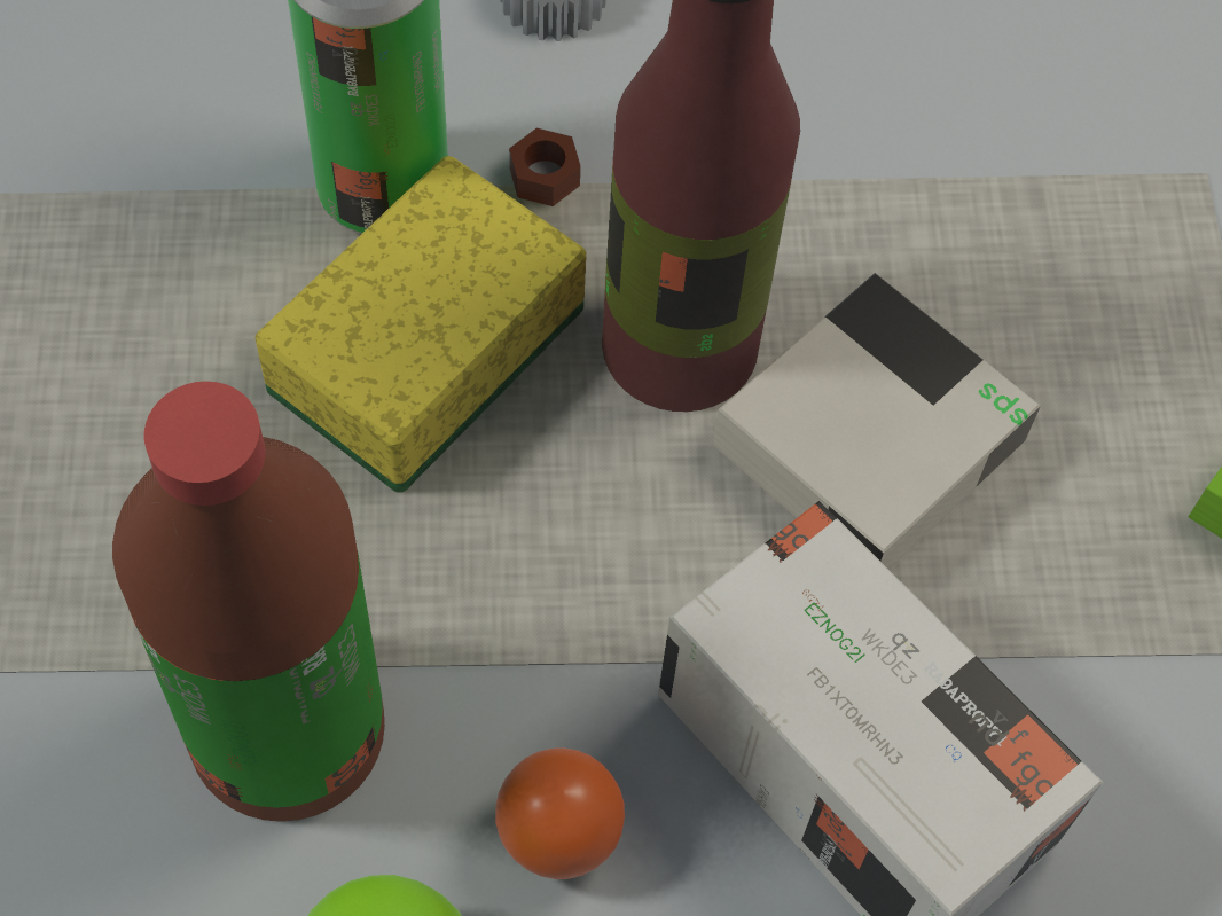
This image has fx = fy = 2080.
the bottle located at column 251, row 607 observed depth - 570 millimeters
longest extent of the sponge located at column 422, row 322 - 114 millimeters
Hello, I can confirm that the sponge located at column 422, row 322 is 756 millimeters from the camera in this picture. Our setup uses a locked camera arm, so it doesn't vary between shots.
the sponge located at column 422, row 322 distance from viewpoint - 756 millimeters
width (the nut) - 27 millimeters
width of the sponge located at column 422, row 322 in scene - 78 millimeters
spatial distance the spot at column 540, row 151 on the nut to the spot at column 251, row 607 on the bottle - 321 millimeters
